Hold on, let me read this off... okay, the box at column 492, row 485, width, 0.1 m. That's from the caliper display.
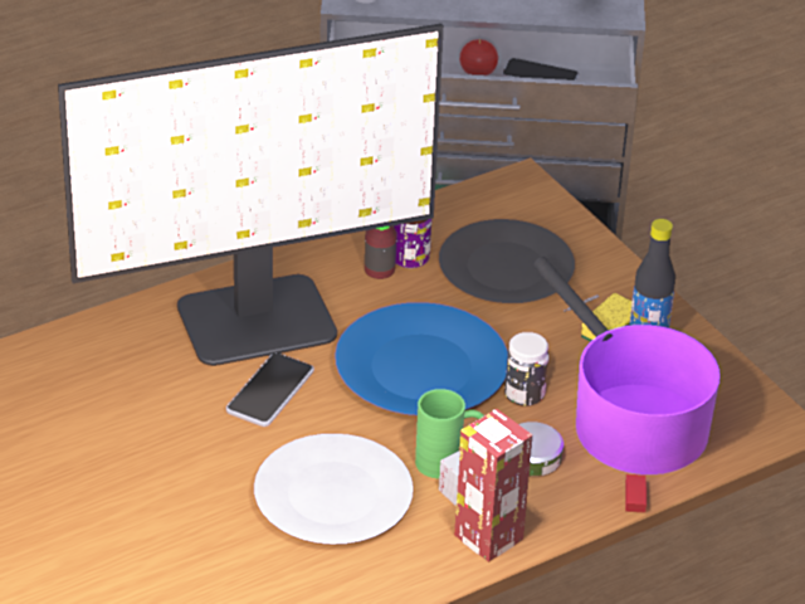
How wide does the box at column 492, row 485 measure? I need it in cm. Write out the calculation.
Physical size ≈ 10.0 cm, as given
No estimate is needed, so the answer is 10.0 cm.
